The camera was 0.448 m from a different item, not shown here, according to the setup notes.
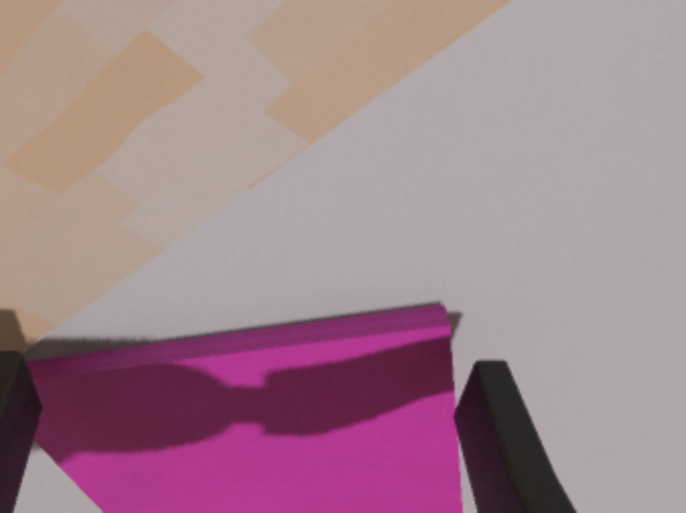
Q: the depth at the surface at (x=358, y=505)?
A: Roughly 0.203 m
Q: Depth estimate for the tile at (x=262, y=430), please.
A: Roughly 0.166 m
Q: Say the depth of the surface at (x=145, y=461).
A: Roughly 0.175 m
